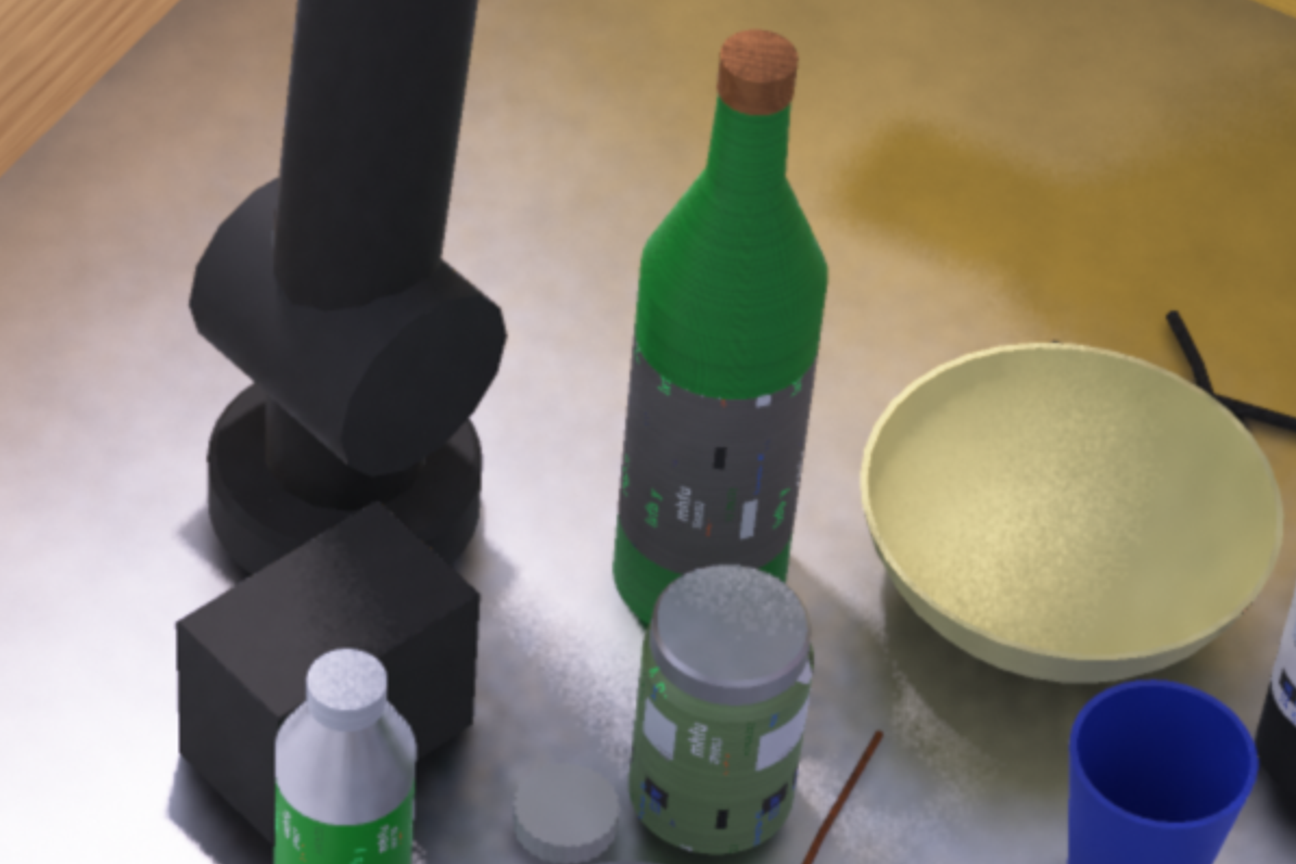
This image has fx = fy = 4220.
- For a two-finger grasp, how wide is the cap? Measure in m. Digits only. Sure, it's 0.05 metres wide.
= 0.05
